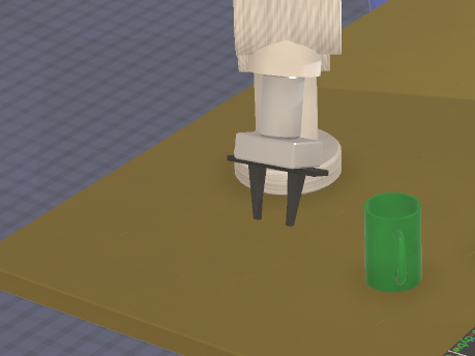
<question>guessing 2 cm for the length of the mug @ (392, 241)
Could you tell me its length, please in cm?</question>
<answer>around 12 cm</answer>
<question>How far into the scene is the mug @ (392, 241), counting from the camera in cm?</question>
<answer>I'd say 336 cm.</answer>
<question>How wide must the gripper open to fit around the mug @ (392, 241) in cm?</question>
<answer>It's about 7 cm across.</answer>
